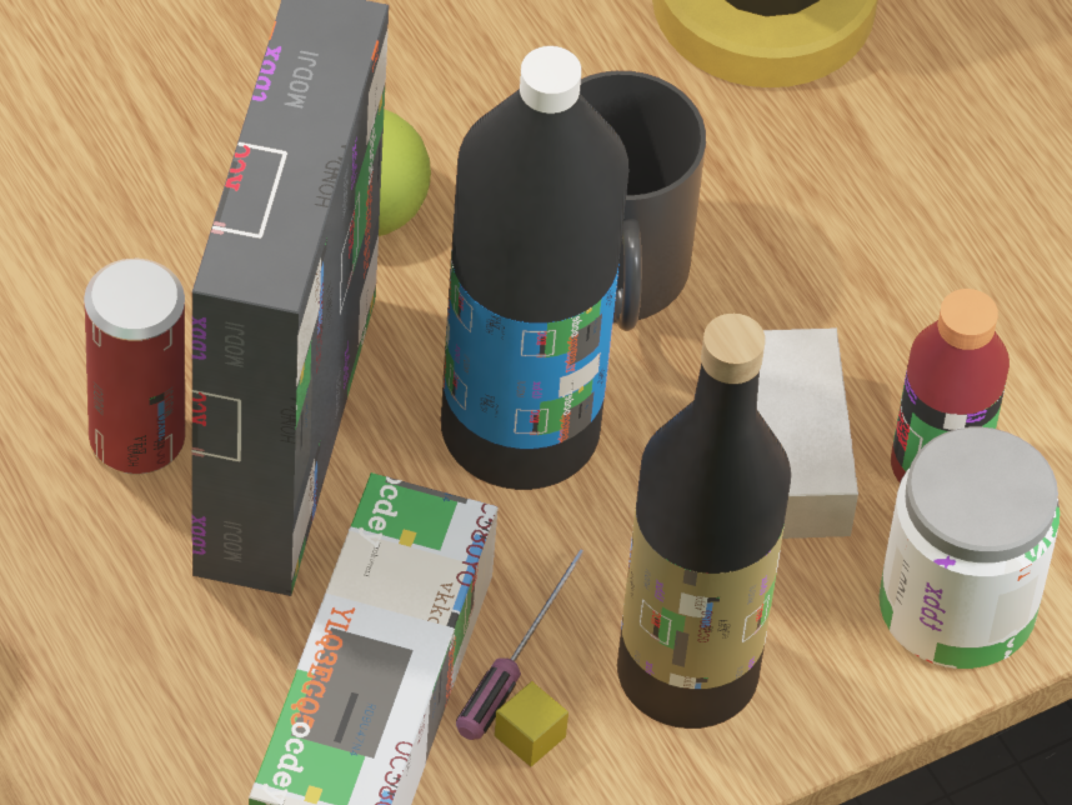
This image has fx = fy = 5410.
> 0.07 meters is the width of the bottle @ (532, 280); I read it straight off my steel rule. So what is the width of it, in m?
0.07 meters wide.
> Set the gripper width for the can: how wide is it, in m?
0.04 meters wide.
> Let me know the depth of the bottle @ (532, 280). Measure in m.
Depth: 2.28 meters.
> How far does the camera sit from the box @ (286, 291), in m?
It's 2.21 meters away.
